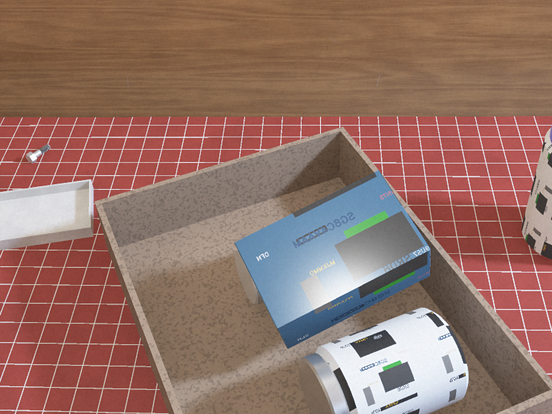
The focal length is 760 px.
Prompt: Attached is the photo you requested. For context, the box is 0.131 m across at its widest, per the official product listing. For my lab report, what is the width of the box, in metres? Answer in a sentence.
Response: That's given as 0.131 m.

